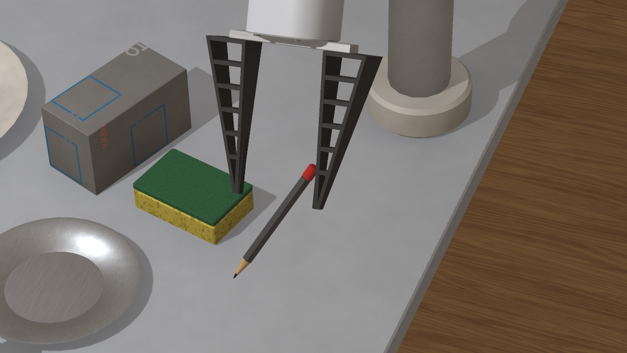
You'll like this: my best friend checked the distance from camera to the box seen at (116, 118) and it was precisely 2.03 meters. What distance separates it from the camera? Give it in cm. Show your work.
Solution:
Depth ≈ 203.0 cm (as stated)
No estimate is needed, so the answer is 203.0 cm.
